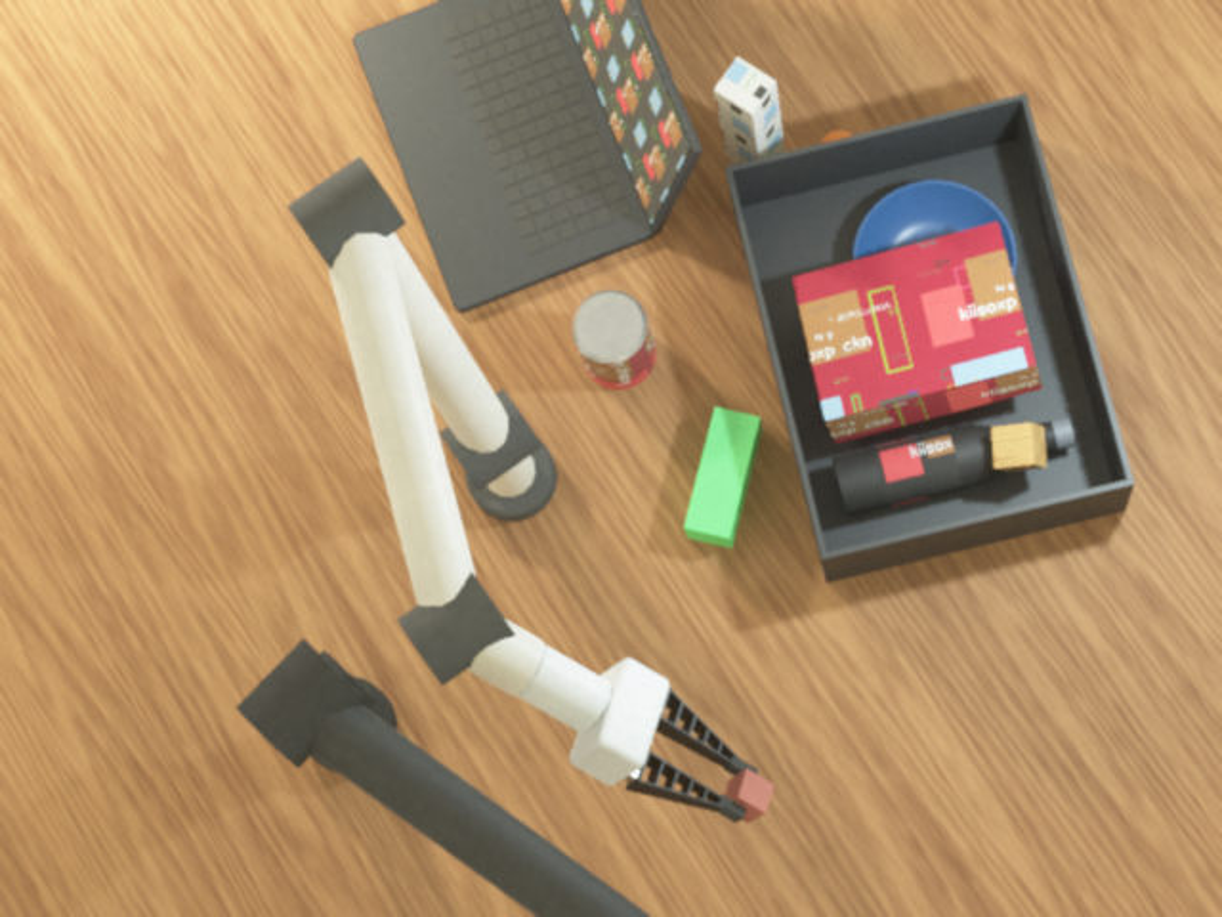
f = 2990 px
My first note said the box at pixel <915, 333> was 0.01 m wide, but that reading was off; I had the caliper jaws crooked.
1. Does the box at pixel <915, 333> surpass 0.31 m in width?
no
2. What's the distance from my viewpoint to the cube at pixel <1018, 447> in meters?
2.84 m
